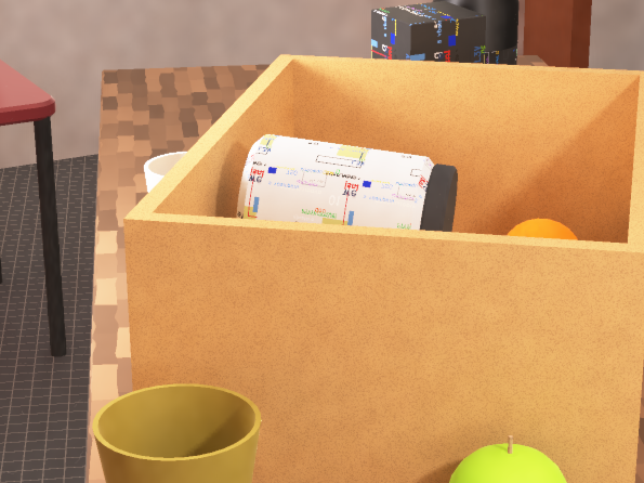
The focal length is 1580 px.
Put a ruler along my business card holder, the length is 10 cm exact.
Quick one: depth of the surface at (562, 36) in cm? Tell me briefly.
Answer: Roughly 397.4 cm from the viewpoint.
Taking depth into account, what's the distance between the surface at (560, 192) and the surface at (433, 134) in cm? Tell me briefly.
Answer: About 11.1 cm apart.
